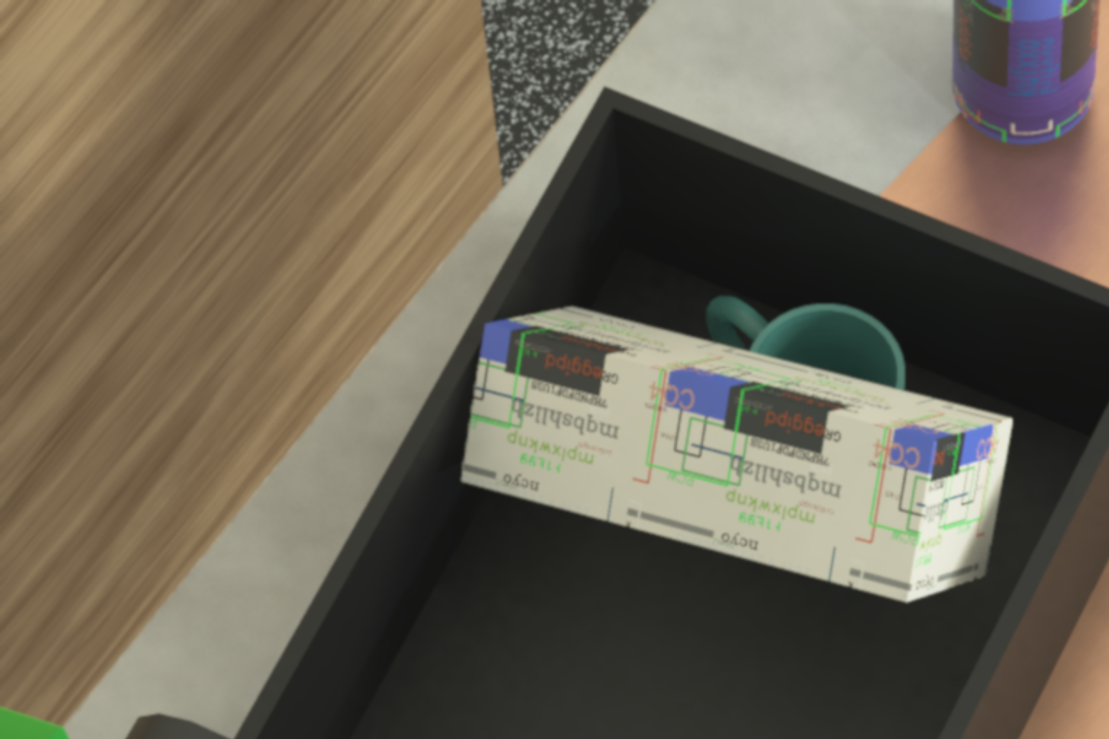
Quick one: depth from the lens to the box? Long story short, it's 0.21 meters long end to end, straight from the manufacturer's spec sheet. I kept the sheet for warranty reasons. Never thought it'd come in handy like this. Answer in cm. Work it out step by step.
Physical span = 21.0 cm (from the question)
Edges: (475, 387), (993, 518)
Span in pixels = √((993 − 475)² + (518 − 387)²) = 534 px
Focal length ≈ 5740 px
Distance = focal length × physical span / span in pixels = 5740 × 21.0 / 534 = 225.7 cm
